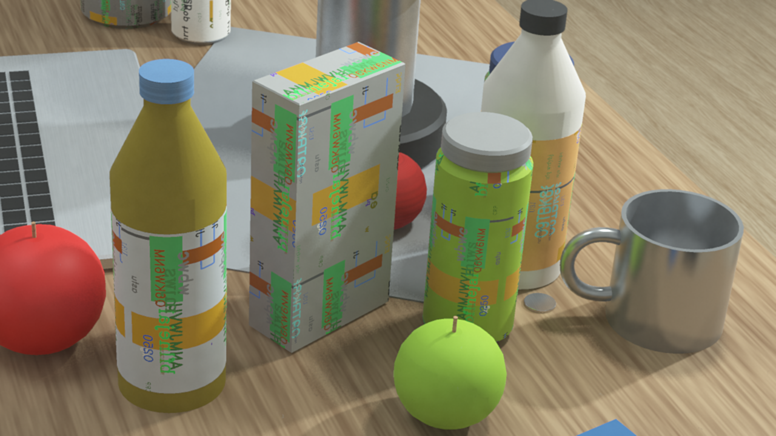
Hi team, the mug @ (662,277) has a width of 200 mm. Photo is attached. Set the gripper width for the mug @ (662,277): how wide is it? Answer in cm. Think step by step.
Physical span = 20.0 cm (as stated)
No estimate is needed, so the answer is 20.0 cm.
